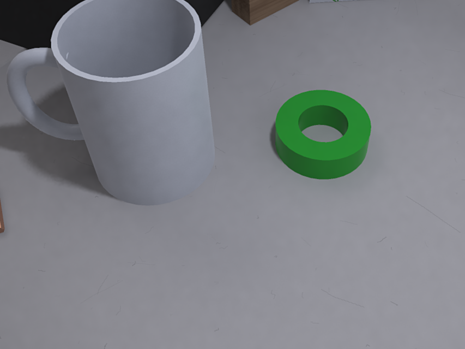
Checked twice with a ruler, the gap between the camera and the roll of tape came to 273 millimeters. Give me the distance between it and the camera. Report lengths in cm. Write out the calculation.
Distance from the camera ≈ 27.3 cm (given)
Answer: 27.3 cm
